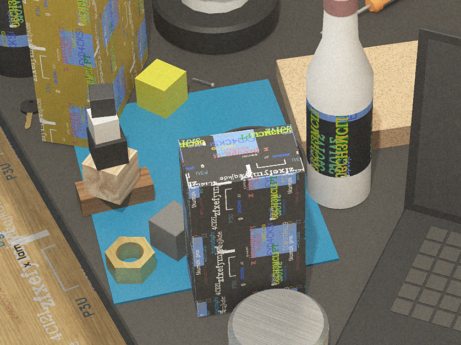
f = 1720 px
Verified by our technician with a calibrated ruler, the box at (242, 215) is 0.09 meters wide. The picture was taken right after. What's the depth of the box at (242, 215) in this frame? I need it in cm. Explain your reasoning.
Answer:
Actual size ≈ 9.0 cm (from the question)
Edge pixels: (184, 224), (305, 216)
Size in pixels = sqrt((305 - 184)^2 + (224 - 216)^2) = 121 px
Depth = focal length * actual size / size in pixels = 1720 * 9.0 / 121 = 127.9 cm
